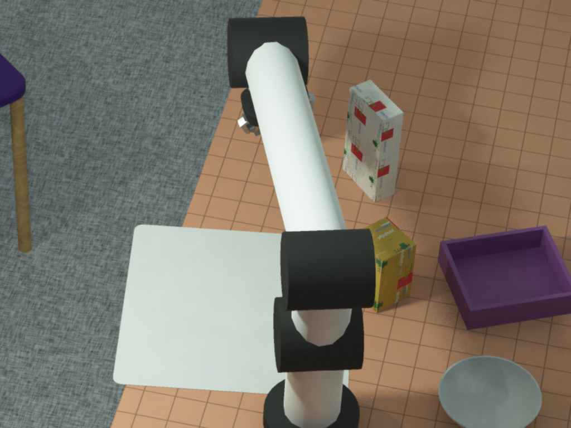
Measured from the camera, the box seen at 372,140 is 3.3 metres away.
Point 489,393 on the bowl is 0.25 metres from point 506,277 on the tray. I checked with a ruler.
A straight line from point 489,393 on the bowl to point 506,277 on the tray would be 0.25 metres long.
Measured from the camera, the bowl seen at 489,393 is 3.14 metres away.
